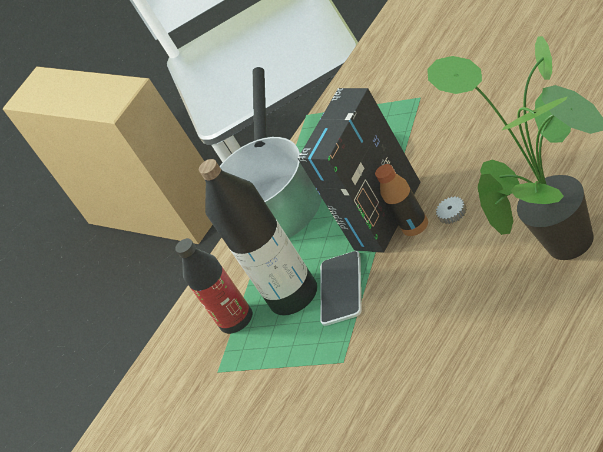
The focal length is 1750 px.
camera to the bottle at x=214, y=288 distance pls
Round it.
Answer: about 2.8 metres
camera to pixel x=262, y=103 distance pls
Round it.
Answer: about 3.1 metres
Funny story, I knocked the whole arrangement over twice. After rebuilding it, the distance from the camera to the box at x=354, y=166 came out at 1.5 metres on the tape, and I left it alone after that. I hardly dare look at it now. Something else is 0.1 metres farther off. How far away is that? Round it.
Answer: 1.6 metres
